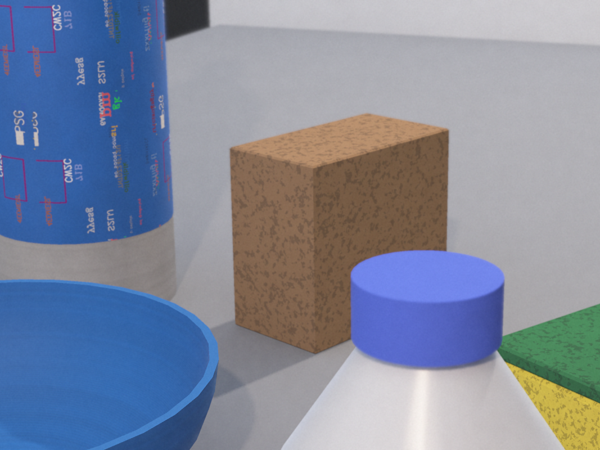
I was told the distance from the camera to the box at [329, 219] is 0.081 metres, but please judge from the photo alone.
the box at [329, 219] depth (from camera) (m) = 0.546
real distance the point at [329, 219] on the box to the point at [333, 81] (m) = 0.603
